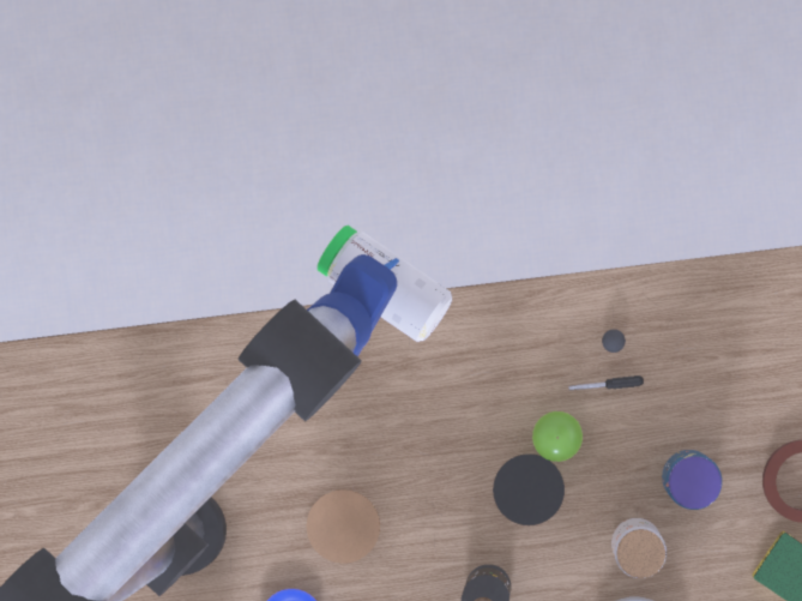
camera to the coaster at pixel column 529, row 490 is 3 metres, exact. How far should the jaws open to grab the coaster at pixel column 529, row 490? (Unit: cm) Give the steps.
Depth = 300.0 cm (from the question)
Edge pixels: (493, 489), (564, 489)
Apparent size = 564 - 493 = 71 px
Focal length ≈ 1930 px
Real size = depth * apparent size / focal length = 300.0 * 71 / 1930 = 11.0 cm
